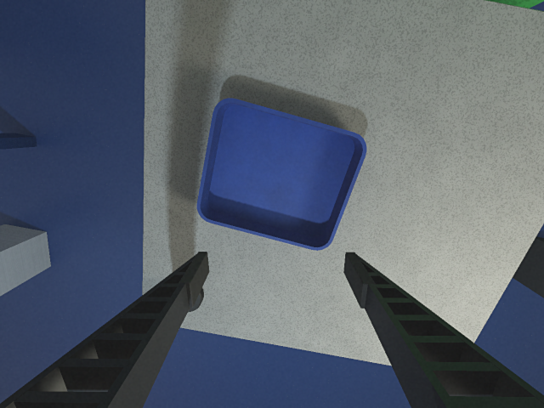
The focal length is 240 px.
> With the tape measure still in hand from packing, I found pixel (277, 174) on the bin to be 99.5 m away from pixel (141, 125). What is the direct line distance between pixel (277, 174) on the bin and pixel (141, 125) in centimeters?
Roughly 99.5 centimetres. The 99.5 m figure must have the wrong number or unit.
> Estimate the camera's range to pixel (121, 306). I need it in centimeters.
~151.2 centimetres.
